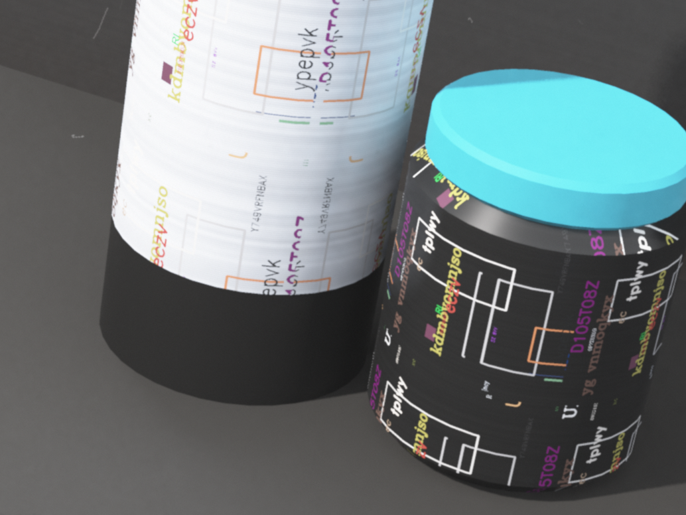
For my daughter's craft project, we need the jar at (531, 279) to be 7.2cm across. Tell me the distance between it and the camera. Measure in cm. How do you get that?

Actual size ≈ 8.4 cm
Opposite edges: (393, 247), (668, 315)
Size in the image = √((668 - 393)² + (315 - 247)²) = 283 px
Focal length ≈ 2210 px
Distance = focal length × actual size / size in the image = 2210 × 8.4 / 283 = 65.6 cm
